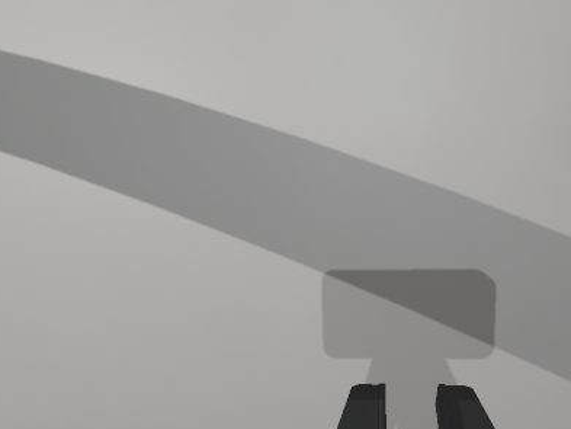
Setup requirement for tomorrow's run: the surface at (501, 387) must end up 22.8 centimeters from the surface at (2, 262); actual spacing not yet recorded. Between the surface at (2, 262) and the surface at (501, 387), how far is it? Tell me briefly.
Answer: Looks like 30.8 centimeters.
